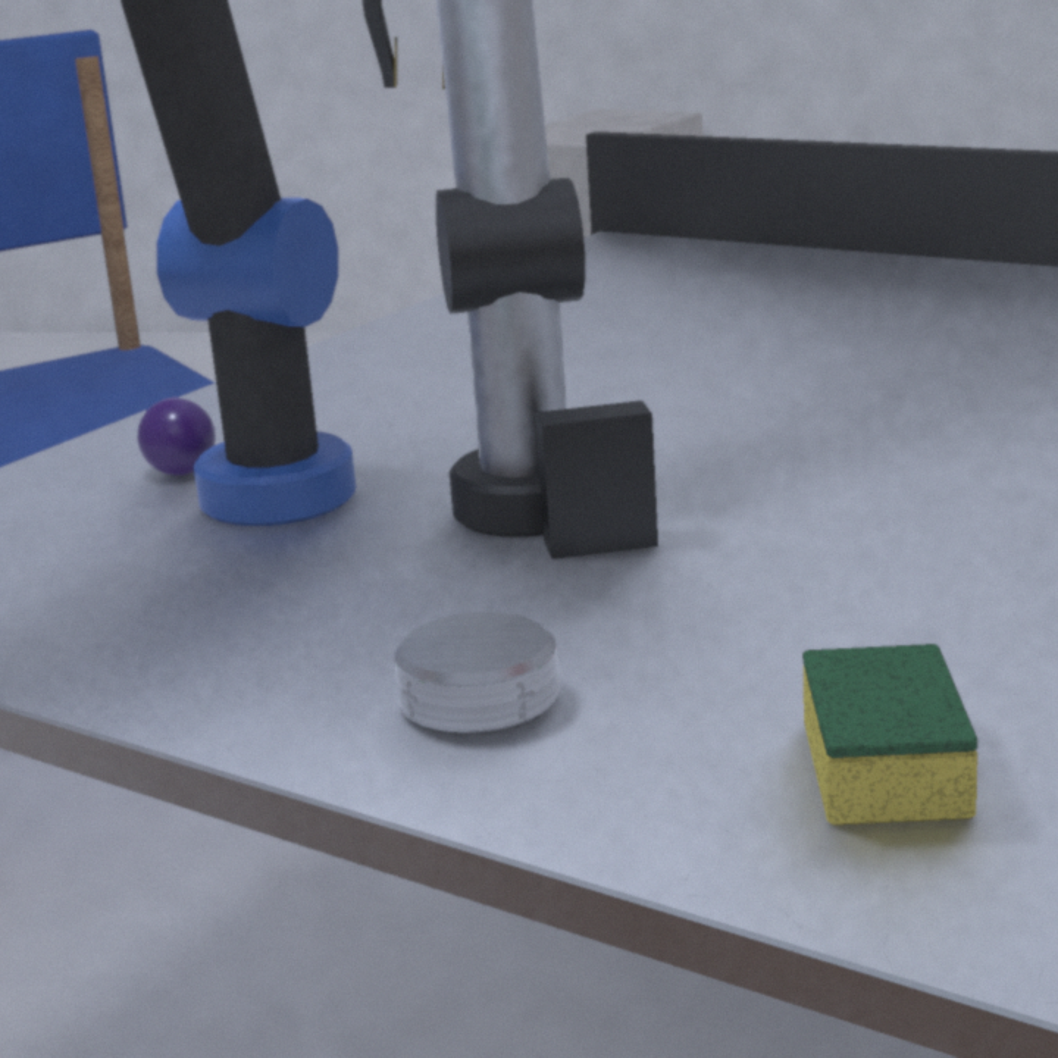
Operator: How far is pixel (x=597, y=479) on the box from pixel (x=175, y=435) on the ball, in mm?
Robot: 350 mm.
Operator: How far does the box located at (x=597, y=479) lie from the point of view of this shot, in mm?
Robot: 1147 mm.
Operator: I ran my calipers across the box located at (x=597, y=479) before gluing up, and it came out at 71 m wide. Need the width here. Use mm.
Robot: 71 m can't be right. It looks like about 71 mm.
